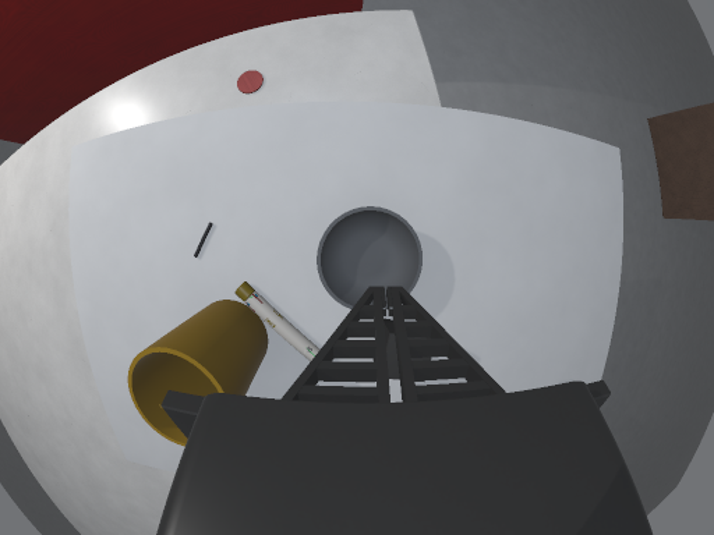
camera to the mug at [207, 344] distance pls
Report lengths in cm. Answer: 16 cm
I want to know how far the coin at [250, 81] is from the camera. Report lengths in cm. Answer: 22.3 cm
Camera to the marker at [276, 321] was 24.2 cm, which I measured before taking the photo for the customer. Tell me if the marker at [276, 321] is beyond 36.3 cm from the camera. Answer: no
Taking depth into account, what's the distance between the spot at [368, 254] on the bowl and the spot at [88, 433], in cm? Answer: 46.3 cm
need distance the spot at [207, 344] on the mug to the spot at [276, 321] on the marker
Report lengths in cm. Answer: 8.5 cm
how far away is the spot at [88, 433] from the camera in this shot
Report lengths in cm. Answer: 25.8 cm
